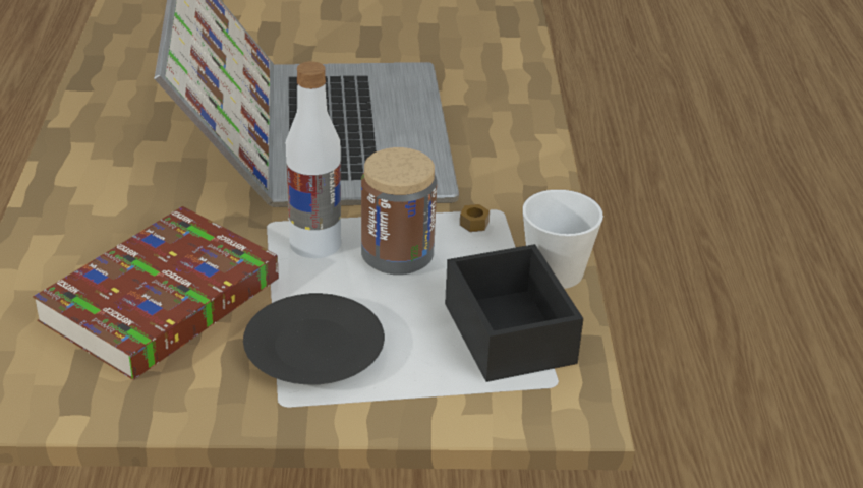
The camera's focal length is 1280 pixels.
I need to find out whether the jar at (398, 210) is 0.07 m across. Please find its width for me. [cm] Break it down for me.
Distance from the camera ≈ 142.0 cm
Opposite edges: (361, 211), (435, 211)
Apparent size = 435 − 361 = 74 px
Physical size = distance from the camera × apparent size ÷ focal length = 142.0 × 74 ÷ 1280 = 8.2 cm
